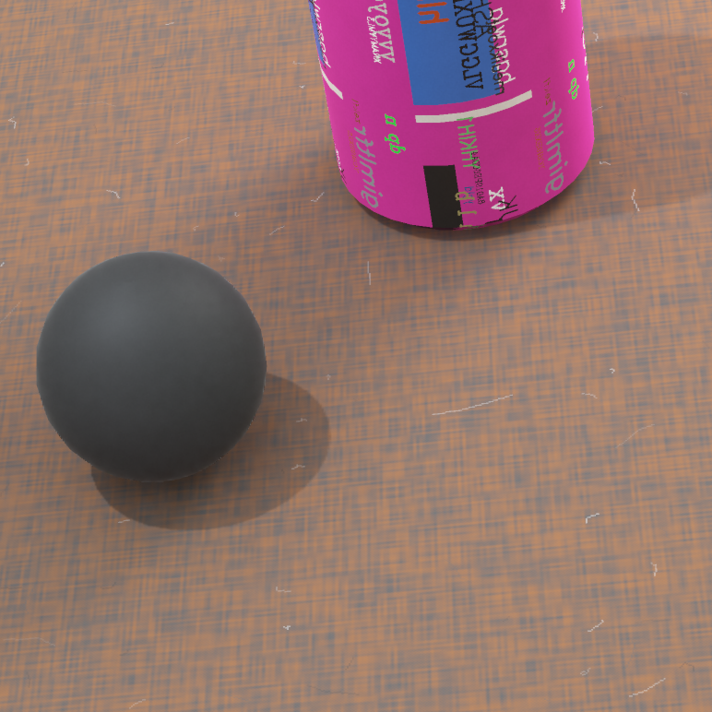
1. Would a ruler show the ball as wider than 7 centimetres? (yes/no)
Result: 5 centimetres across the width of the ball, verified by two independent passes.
No
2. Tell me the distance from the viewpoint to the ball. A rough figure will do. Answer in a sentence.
Relative to the camera, the ball sits at a depth of 57 centimetres.
